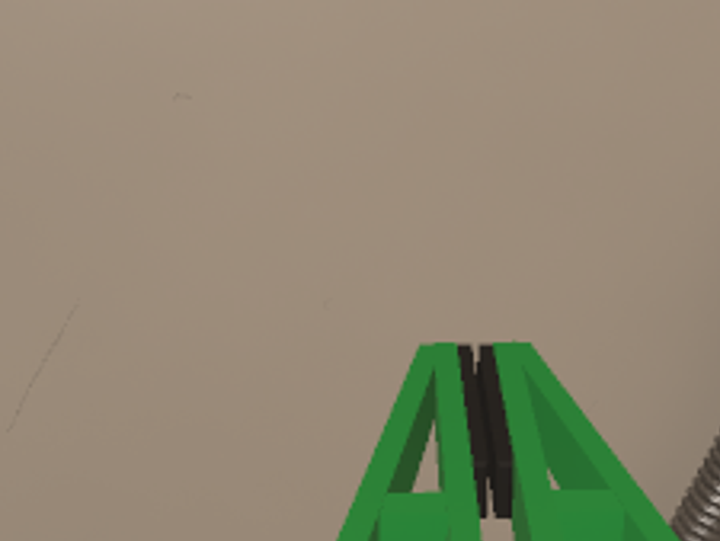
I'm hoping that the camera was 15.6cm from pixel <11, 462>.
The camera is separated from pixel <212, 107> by 17.1cm.
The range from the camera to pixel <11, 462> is 19.7cm.
